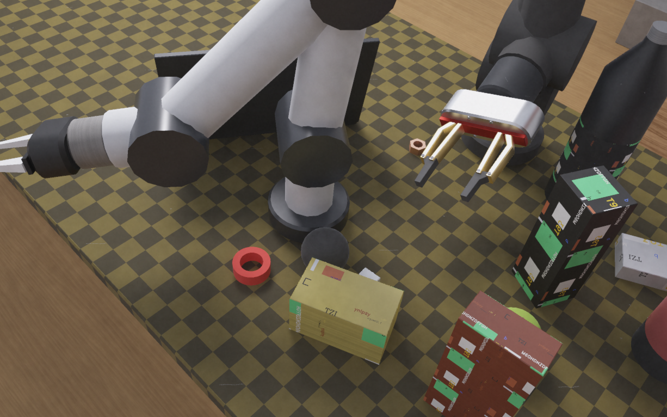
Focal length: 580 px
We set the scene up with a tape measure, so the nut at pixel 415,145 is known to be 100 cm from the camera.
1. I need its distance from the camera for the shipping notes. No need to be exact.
100 cm
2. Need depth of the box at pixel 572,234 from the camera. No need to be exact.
around 69 cm
